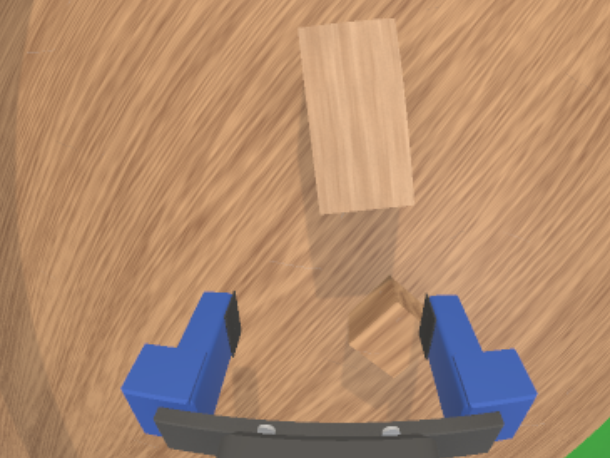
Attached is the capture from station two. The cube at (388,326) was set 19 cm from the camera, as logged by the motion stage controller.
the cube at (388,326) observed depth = 19 cm
